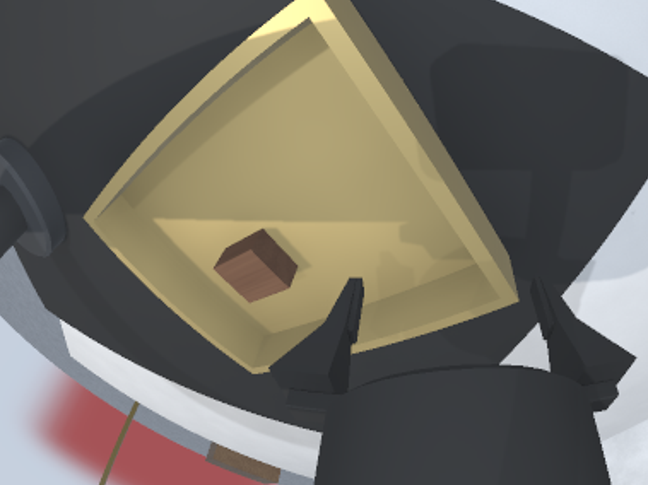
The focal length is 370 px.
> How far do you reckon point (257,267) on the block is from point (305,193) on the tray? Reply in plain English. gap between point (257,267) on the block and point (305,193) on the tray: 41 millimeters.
Measured in 3D, the distance from point (257,267) on the block to point (305,193) on the tray is 41 millimeters.
